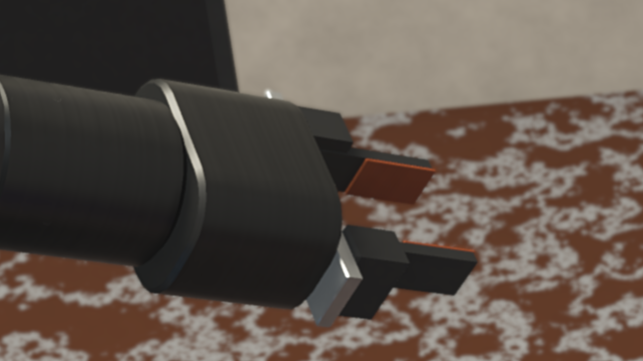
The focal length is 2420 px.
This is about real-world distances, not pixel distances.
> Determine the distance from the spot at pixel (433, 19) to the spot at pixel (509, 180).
About 269 mm.
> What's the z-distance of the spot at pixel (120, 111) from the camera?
About 737 mm.
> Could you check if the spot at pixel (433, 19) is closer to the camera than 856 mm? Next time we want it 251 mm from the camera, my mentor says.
No.
